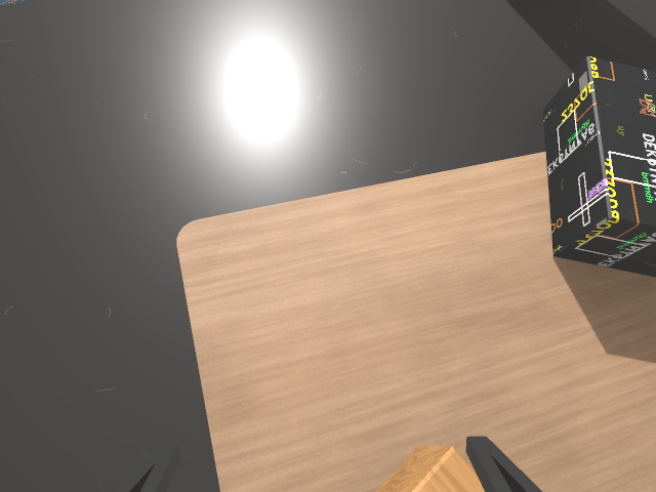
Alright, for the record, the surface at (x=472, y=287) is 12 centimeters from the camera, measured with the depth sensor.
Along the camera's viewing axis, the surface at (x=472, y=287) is 12 centimeters out.
